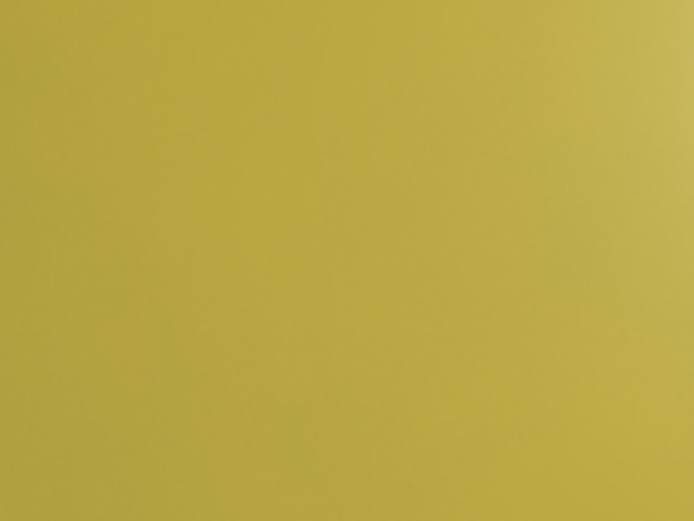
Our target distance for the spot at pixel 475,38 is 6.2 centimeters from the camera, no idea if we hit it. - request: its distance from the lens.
12.8 centimeters
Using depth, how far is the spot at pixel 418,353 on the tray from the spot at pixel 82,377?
4 centimeters
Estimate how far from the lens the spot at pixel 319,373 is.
12.4 centimeters
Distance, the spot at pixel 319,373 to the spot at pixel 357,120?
3 centimeters
